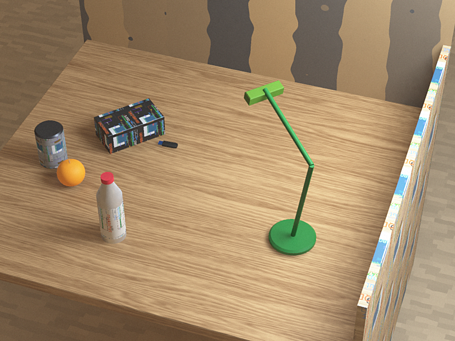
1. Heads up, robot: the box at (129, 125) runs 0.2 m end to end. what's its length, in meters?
0.2 m
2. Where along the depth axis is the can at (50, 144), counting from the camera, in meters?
approx. 2.8 m
